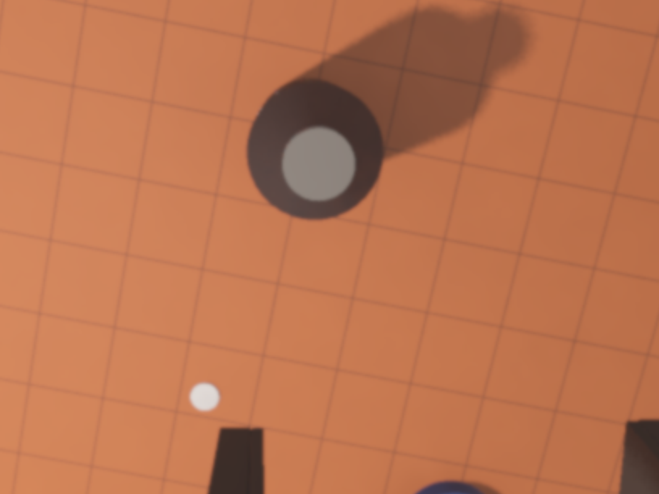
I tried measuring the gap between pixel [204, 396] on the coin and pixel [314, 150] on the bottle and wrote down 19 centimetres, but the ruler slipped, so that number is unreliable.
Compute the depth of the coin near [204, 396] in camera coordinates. ~59.6 centimetres
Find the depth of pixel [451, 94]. ~56.9 centimetres
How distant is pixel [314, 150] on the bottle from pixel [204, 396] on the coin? ~25.4 centimetres
